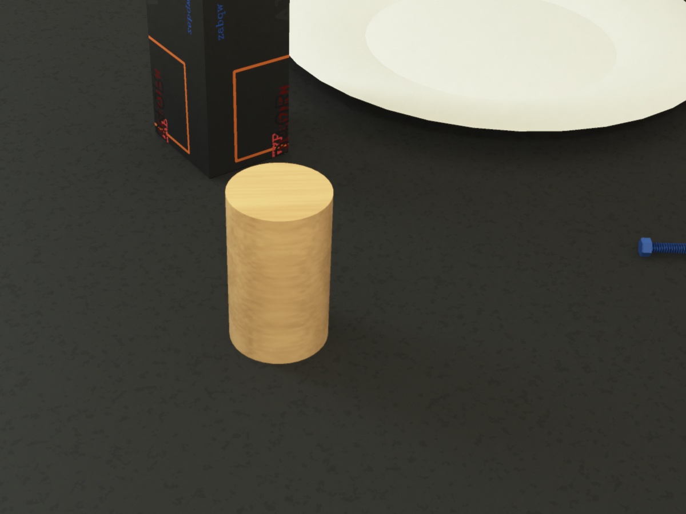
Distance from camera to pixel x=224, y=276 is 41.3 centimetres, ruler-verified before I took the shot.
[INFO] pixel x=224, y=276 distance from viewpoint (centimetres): 41.3
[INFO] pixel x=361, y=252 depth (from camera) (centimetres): 42.8
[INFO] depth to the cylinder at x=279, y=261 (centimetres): 35
